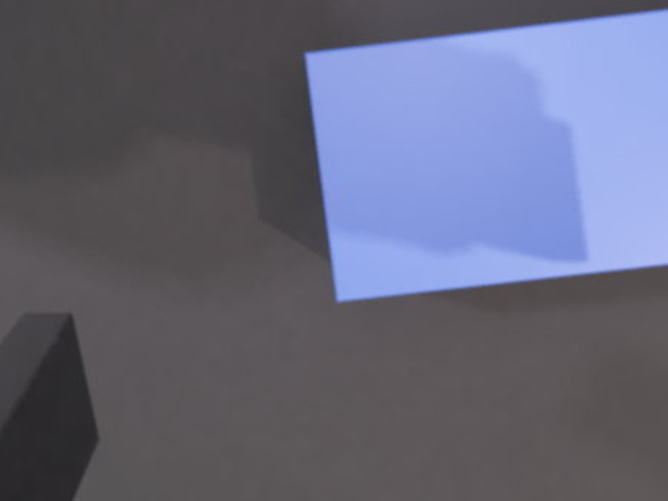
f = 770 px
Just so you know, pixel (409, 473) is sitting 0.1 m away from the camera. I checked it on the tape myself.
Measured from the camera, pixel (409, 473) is 0.1 m away.
